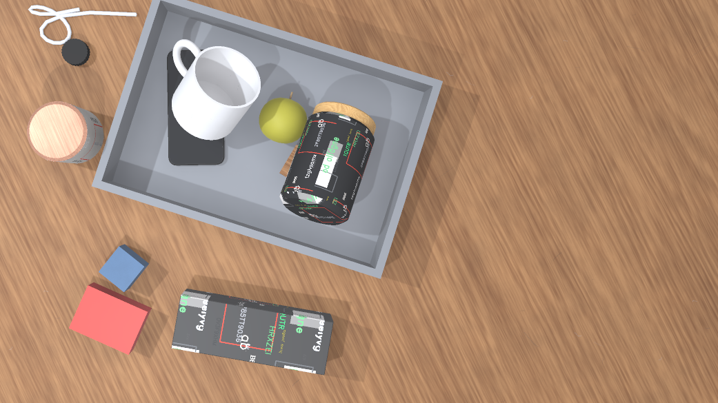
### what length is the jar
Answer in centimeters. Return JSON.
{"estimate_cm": 15.1}

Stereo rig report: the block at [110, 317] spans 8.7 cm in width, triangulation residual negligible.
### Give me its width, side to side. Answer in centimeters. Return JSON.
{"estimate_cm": 8.7}

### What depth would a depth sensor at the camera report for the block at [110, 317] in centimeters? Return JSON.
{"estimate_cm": 115.8}

